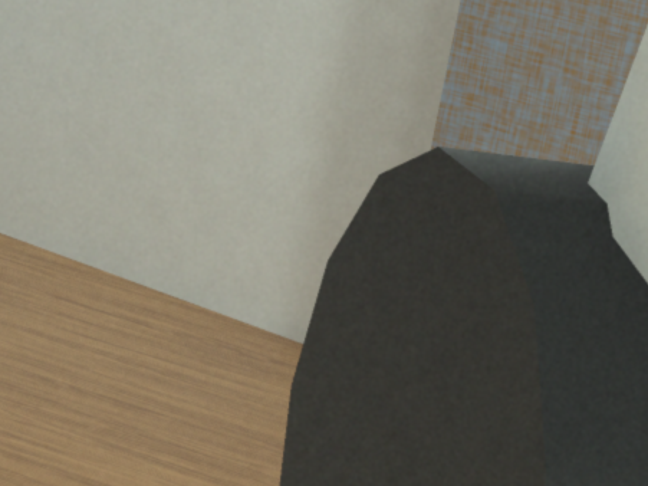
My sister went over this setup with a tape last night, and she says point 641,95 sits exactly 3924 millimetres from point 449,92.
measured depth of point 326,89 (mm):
4860
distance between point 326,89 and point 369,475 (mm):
4378
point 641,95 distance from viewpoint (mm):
455
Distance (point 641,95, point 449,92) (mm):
3924
